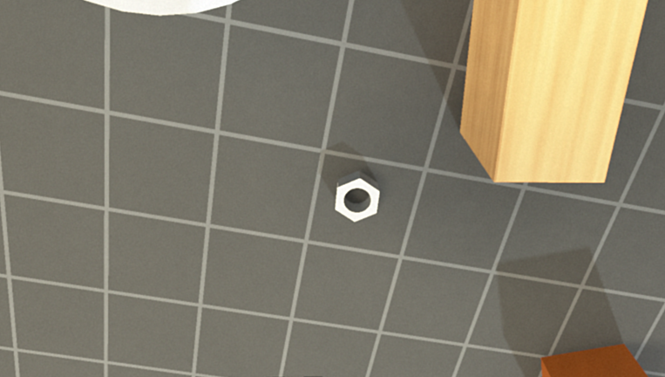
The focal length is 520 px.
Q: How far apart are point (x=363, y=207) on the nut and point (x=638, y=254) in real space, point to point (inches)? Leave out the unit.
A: 4.8
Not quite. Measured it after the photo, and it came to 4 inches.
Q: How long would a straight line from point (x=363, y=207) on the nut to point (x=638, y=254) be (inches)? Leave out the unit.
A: 4
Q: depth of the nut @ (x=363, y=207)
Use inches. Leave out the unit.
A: 6.8
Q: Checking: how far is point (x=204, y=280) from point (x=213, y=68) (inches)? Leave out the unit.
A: 3
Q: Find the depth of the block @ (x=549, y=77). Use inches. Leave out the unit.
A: 4.6
